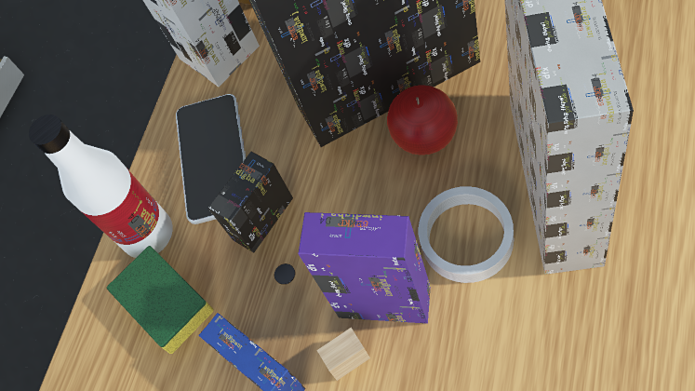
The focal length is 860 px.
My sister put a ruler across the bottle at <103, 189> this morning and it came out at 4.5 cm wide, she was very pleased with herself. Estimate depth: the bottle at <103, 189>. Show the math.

True size = 4.5 cm (your figure)
Edges: (77, 208), (120, 161)
Size in the image = √((120 - 77)² + (208 - 161)²) = 64 px
Depth = focal length × true size / size in the image = 860 × 4.5 / 64 = 60.5 cm
